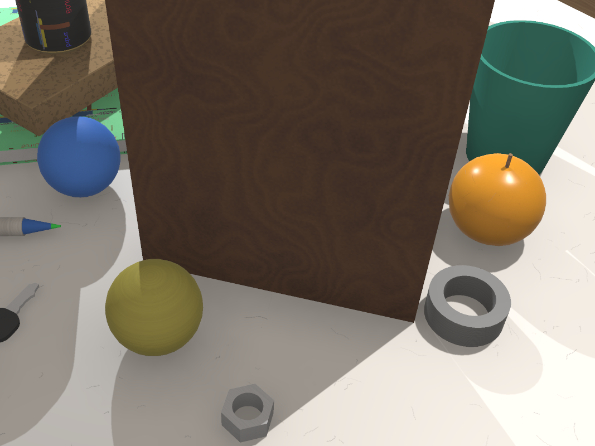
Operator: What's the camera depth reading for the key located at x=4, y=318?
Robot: 45.2 centimeters.
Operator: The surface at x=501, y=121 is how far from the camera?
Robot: 52.9 centimeters.
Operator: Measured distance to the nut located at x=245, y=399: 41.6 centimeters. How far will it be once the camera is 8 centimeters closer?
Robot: 33.6 centimeters.
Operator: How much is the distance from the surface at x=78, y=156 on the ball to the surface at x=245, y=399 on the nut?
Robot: 20.1 centimeters.
